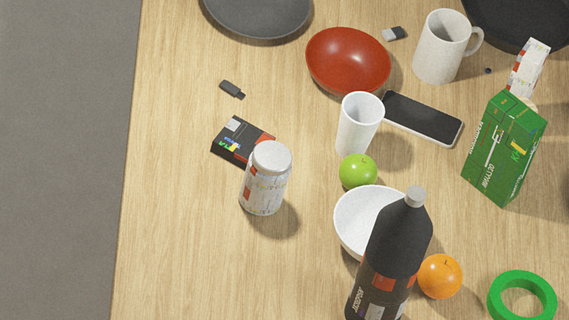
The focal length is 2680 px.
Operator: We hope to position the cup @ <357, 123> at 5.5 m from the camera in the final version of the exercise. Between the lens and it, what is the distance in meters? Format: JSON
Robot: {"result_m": 4.29}
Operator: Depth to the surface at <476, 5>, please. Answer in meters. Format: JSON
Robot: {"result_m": 4.65}
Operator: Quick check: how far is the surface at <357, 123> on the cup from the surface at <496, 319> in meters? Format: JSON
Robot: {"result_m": 0.39}
